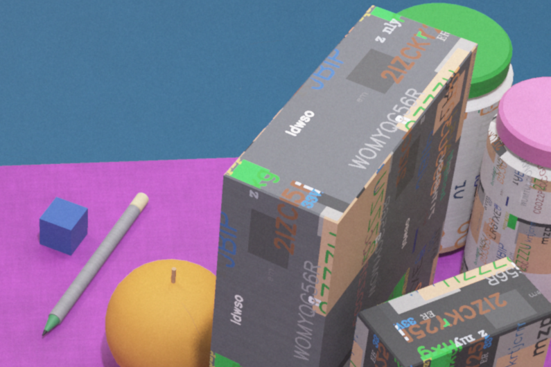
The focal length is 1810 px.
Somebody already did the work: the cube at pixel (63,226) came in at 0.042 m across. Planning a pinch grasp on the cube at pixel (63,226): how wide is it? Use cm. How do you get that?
Real size = 4.2 cm (as stated)
Answer: 4.2 cm
